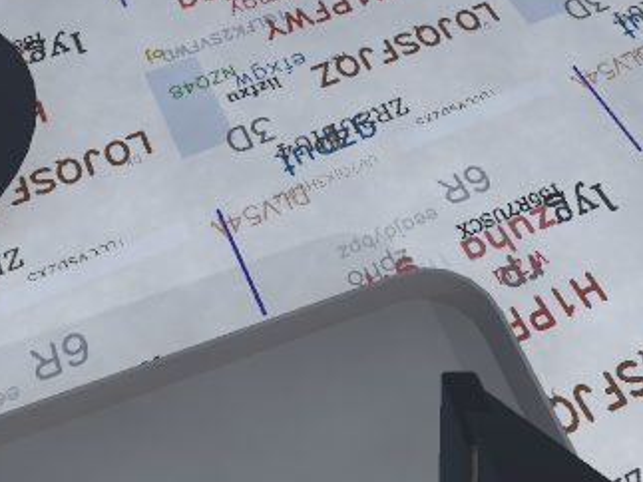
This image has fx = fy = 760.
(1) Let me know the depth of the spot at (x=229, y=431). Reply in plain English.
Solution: About 372 millimetres.
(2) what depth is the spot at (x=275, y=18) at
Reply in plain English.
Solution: It's roughly 490 millimetres from the lens.
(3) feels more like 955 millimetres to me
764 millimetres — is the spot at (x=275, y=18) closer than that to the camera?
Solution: yes
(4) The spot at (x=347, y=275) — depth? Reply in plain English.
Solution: It's about 411 millimetres away.
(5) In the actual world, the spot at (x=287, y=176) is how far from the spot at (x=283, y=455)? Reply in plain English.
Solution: Around 156 millimetres, point to point.
